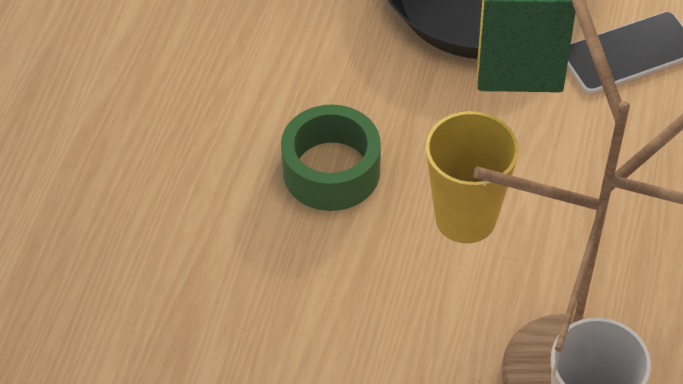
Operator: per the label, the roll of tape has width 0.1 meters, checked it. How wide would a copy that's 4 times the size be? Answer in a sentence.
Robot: It works out to 0.4 meters.
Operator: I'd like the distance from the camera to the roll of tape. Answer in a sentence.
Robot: It's 1.59 meters away.
